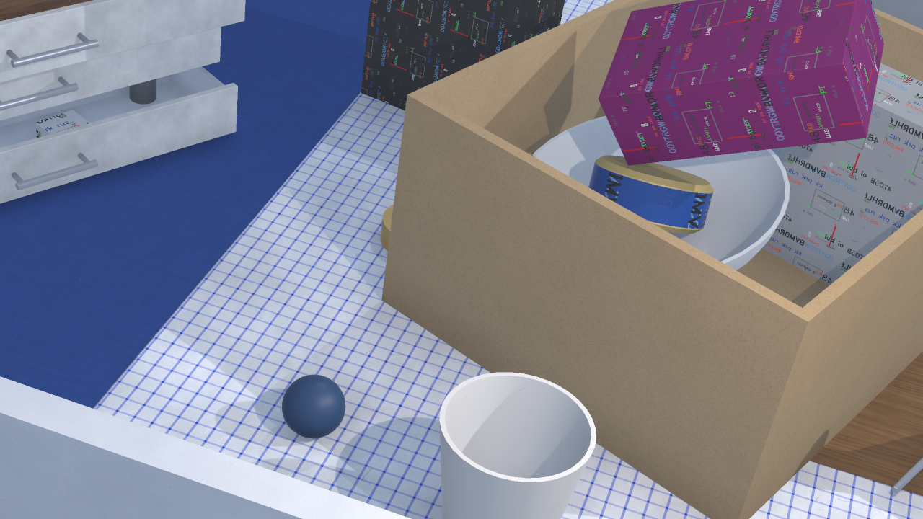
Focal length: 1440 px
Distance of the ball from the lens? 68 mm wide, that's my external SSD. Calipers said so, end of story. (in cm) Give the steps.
Actual size ≈ 3.9 cm
Endpoints: (282, 406), (345, 406)
Size in the image = 345 − 282 = 63 px
Distance = focal length × actual size / size in the image = 1440 × 3.9 / 63 = 89.1 cm
